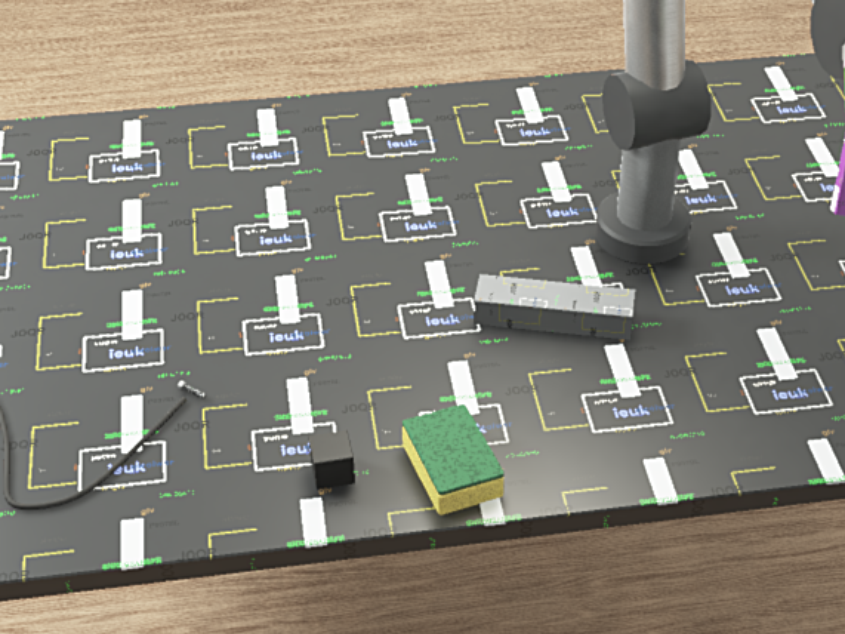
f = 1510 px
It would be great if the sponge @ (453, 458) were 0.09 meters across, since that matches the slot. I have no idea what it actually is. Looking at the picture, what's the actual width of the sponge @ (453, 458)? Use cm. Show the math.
Distance: about 153.4 cm
Edge pixels: (419, 475), (486, 441)
Size in pixels = sqrt((486 - 419)^2 + (475 - 441)^2) = 75 px
Real size = distance * size in pixels / focal length = 153.4 * 75 / 1510 = 7.6 cm
